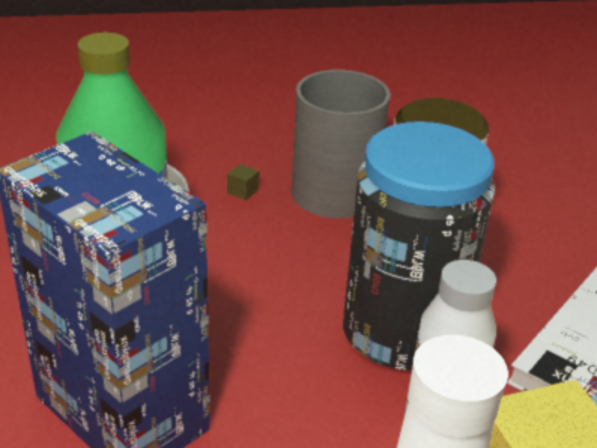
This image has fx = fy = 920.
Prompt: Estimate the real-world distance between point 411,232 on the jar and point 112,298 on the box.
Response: around 190 mm

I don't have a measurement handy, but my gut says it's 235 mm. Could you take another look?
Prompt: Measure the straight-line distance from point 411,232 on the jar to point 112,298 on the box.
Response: around 190 mm

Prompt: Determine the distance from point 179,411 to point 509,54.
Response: around 649 mm

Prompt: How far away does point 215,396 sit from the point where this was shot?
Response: around 594 mm

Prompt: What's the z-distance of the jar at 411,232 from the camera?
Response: around 549 mm

